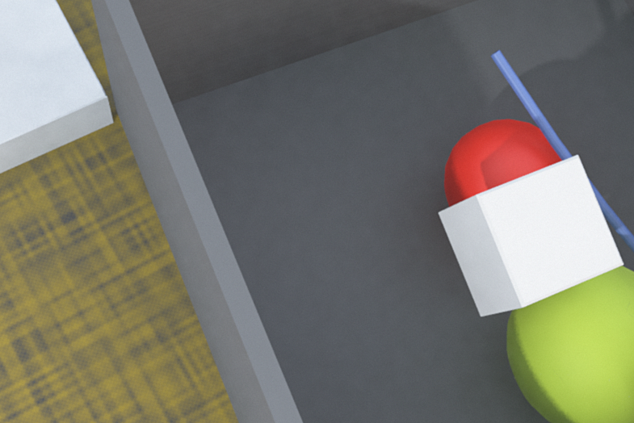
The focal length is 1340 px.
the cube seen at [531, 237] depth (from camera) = 55.8 cm
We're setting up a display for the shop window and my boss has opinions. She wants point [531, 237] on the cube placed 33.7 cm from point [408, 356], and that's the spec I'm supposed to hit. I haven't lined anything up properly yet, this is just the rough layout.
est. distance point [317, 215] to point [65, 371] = 15.2 cm
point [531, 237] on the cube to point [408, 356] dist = 13.8 cm
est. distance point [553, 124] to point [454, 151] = 8.5 cm
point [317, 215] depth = 70.4 cm
